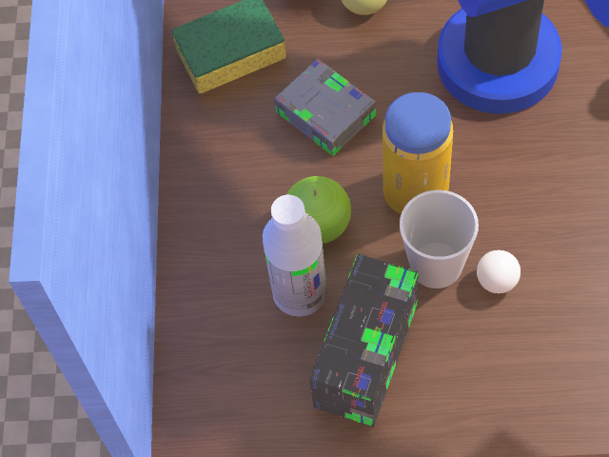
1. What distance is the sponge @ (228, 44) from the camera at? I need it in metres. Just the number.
1.46
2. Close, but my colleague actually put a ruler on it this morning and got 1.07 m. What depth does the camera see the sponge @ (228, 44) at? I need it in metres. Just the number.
1.07
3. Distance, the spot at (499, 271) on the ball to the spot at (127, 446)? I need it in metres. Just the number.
0.29
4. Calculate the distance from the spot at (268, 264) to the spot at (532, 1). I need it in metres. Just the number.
0.27
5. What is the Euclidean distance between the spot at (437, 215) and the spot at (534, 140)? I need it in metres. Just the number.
0.12
